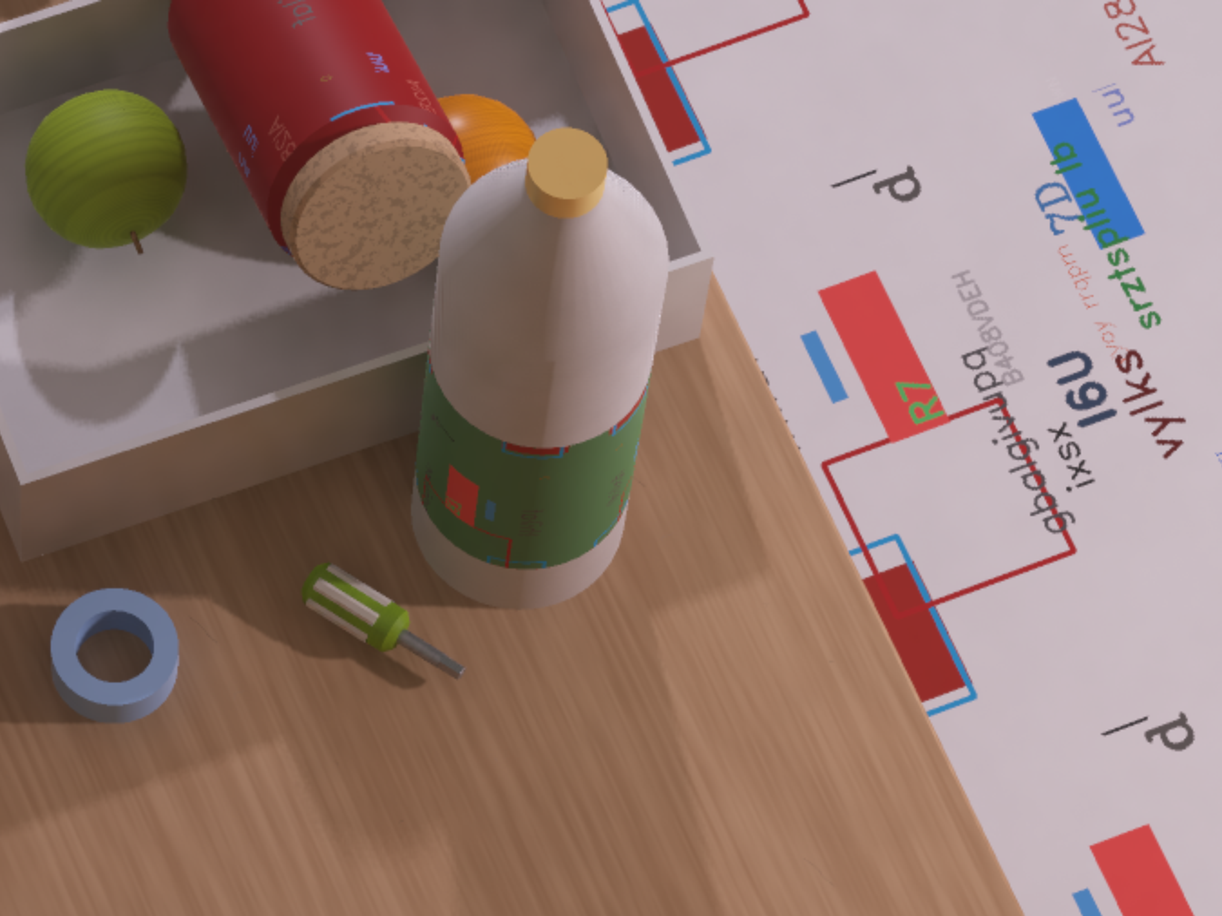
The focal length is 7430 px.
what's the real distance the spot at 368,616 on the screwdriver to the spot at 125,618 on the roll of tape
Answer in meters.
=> 0.1
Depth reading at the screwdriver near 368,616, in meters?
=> 3.01
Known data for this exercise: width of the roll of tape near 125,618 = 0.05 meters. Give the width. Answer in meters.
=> 0.05
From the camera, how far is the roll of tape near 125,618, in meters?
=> 2.99
